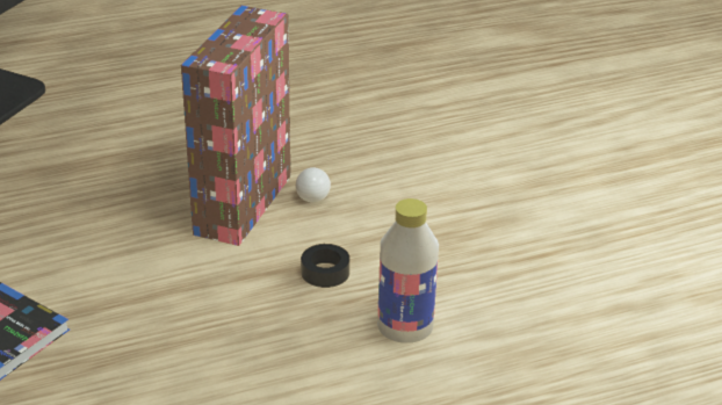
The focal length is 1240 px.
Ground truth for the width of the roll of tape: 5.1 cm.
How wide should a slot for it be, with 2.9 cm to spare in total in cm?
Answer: 8 cm
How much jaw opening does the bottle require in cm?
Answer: 5.4 cm
